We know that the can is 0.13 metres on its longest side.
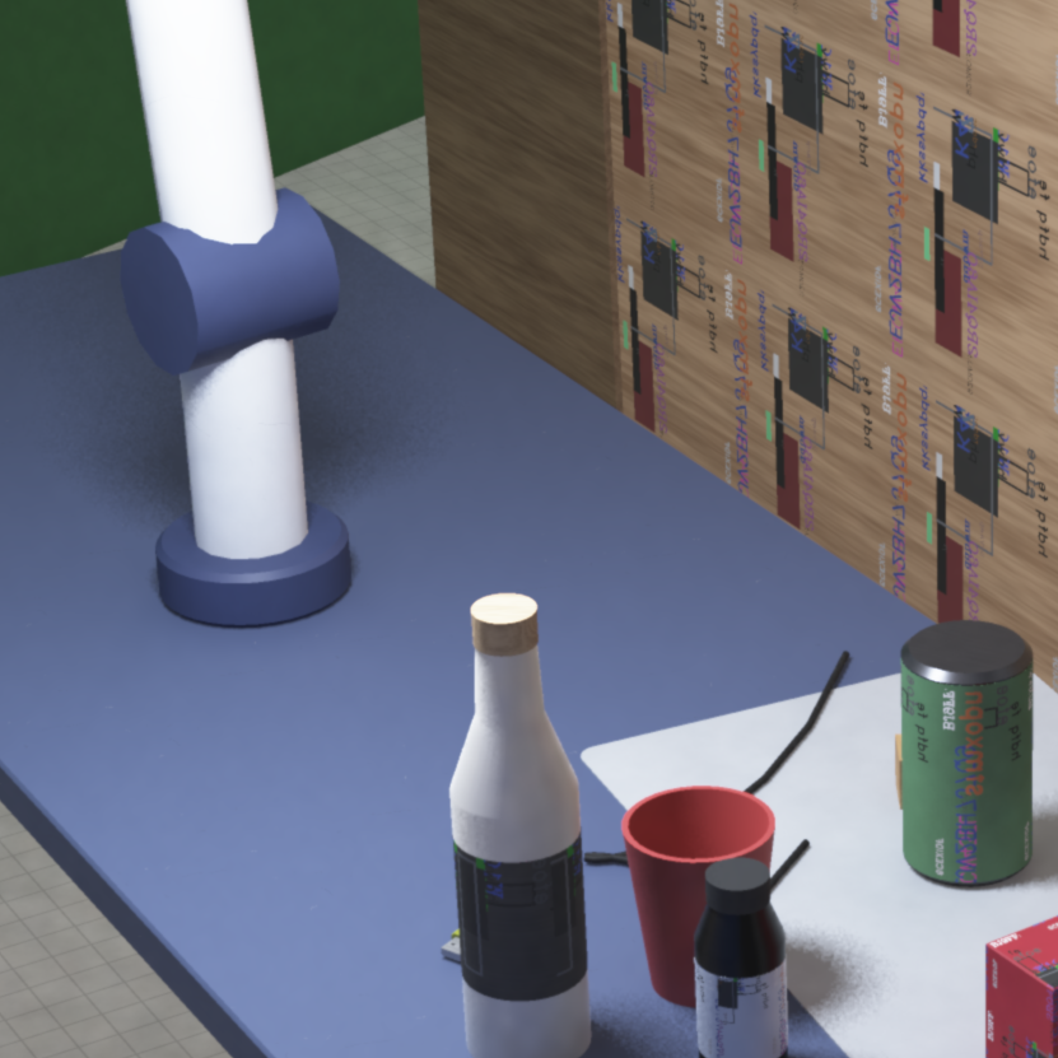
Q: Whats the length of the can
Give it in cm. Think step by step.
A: True span = 13.0 cm, as given
No estimate is needed, so the answer is 13.0 cm.
